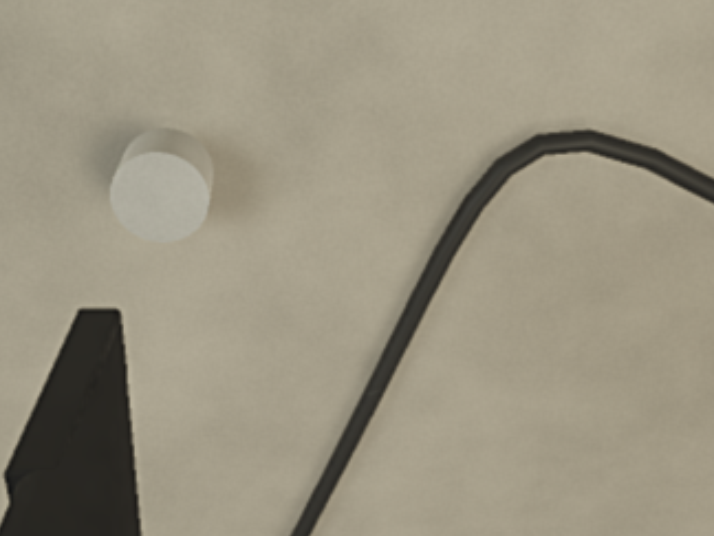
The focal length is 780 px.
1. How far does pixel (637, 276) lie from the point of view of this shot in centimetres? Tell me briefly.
Somewhere near 22.3 centimetres.
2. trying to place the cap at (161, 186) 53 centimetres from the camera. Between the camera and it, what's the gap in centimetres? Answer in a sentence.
It's roughly 17.7 centimetres from the lens.
